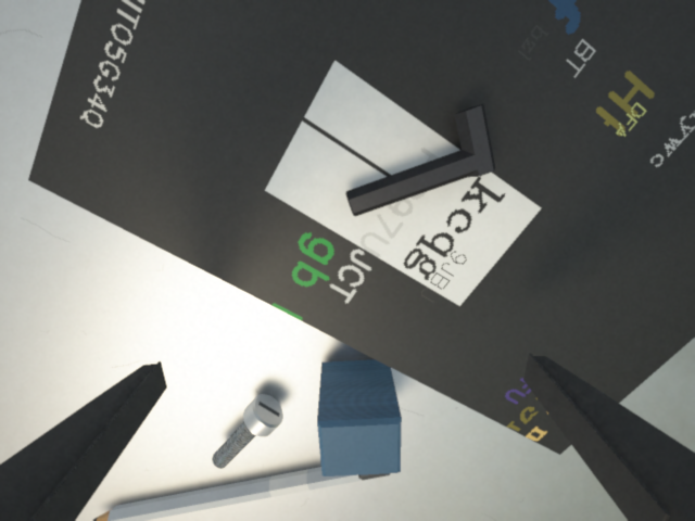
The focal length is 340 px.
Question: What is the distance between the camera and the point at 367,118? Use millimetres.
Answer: approx. 85 millimetres

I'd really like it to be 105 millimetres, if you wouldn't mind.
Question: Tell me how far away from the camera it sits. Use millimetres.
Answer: approx. 85 millimetres

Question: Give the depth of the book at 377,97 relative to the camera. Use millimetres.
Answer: approx. 83 millimetres

